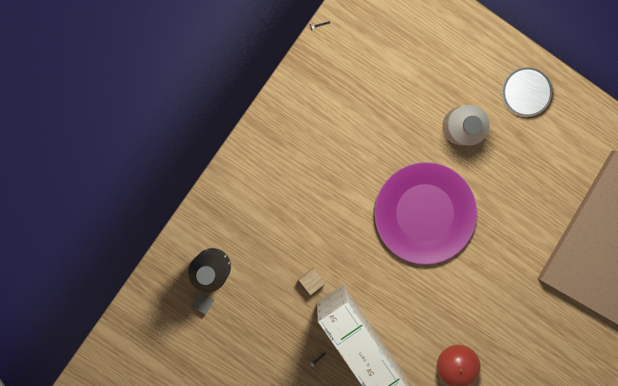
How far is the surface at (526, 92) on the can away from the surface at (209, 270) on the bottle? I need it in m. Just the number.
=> 0.63
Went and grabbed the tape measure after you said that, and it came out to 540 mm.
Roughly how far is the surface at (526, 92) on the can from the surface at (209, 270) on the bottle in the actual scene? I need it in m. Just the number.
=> 0.54
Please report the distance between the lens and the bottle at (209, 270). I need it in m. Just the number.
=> 2.21
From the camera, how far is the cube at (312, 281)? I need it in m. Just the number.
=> 2.35
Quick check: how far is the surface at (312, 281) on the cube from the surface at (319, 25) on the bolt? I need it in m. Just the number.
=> 0.38
